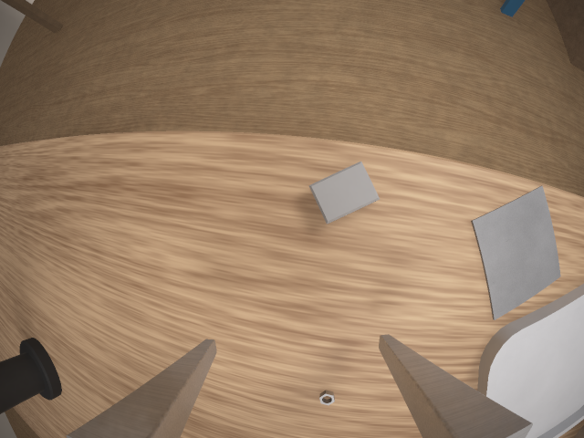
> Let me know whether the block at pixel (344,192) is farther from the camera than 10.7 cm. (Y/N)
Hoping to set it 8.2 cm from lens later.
Y.
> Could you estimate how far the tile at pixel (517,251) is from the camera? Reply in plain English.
Somewhere near 13.7 cm.
